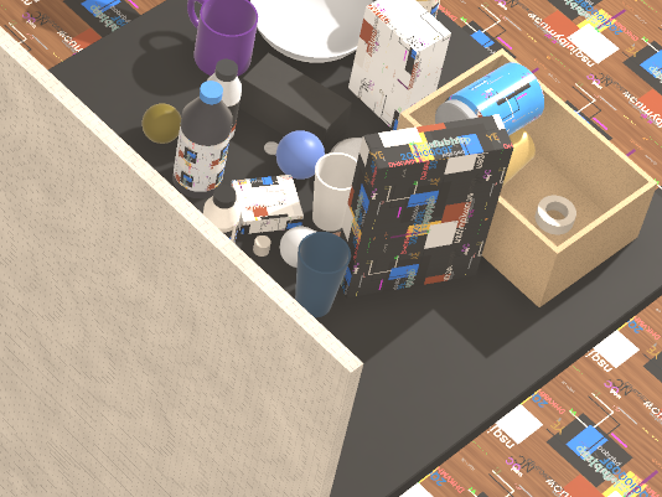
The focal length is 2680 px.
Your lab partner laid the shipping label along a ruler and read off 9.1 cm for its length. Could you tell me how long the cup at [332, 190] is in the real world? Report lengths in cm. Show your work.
Depth ≈ 361.4 cm
Endpoints: (321, 228), (338, 153)
Apparent size = sqrt((338 - 321)^2 + (228 - 153)^2) = 77 px
Real size = depth * apparent size / focal length = 361.4 * 77 / 2680 = 10.4 cm
